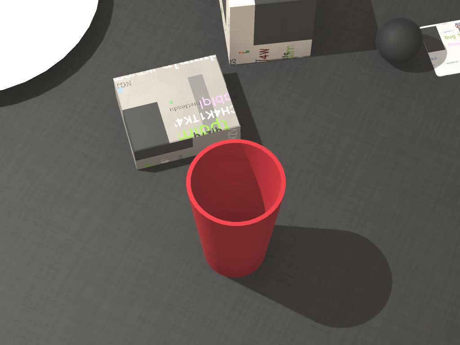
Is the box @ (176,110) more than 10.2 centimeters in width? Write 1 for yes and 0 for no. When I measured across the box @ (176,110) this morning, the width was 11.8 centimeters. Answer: 1
